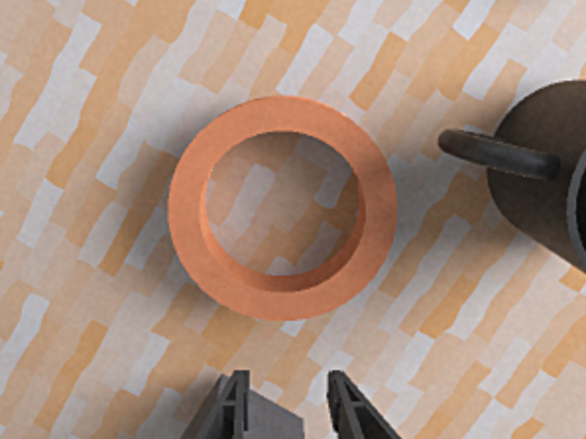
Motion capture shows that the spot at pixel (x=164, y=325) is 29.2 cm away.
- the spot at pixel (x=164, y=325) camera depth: 29.2 cm
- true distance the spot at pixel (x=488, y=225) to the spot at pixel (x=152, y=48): 17.1 cm
